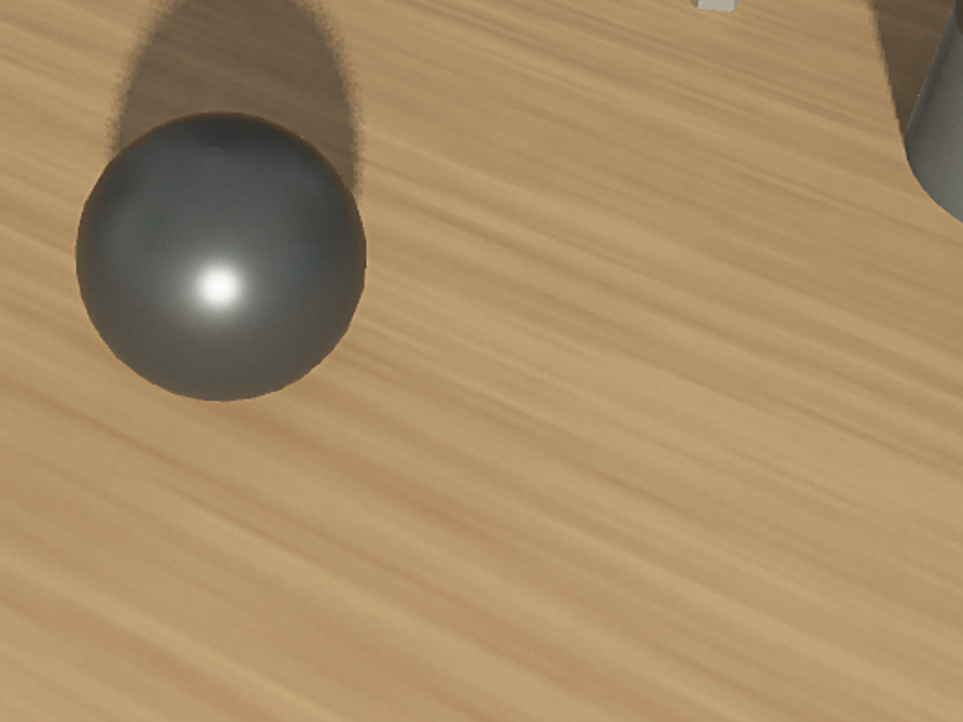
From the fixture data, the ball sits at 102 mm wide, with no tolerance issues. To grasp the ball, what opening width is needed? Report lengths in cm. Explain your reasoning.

True size ≈ 10.2 cm (your figure)
So the width is 10.2 cm.
